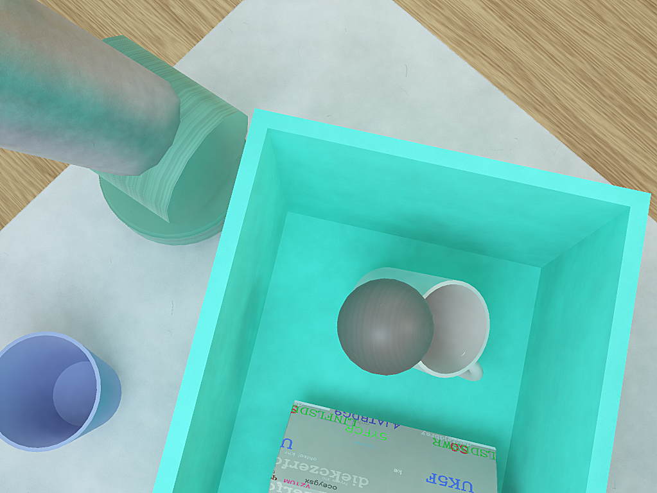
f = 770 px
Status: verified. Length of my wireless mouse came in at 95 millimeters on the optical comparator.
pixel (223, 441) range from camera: 627 millimeters
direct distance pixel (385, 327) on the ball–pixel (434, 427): 209 millimeters
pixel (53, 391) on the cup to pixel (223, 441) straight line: 169 millimeters
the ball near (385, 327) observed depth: 502 millimeters
